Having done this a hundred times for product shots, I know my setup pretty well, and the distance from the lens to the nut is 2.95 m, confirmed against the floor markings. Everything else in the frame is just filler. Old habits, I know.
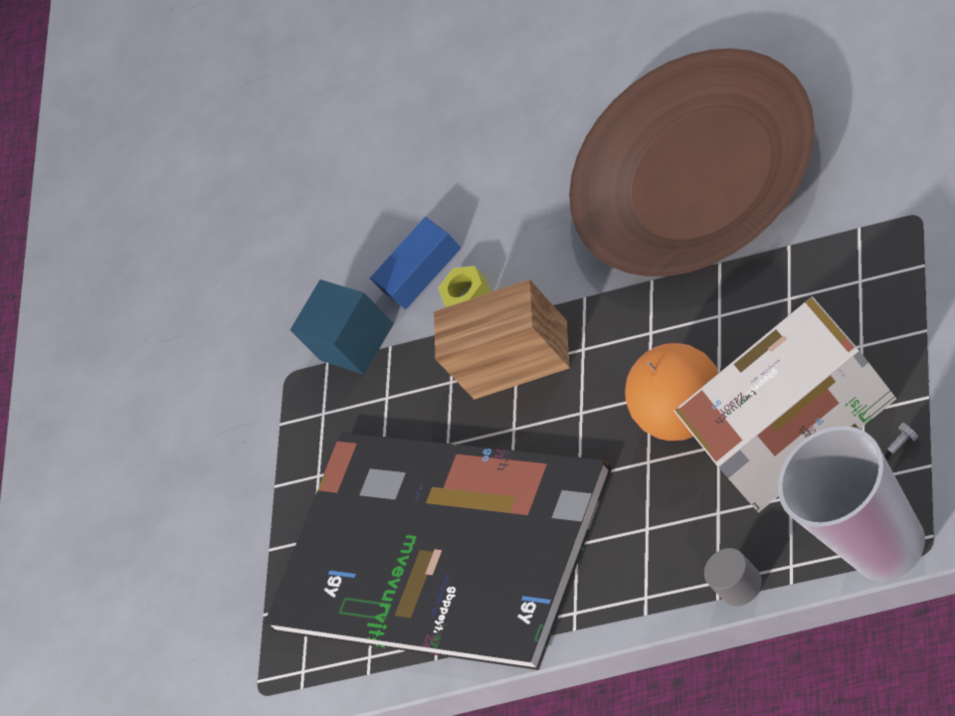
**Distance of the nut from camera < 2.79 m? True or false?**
False

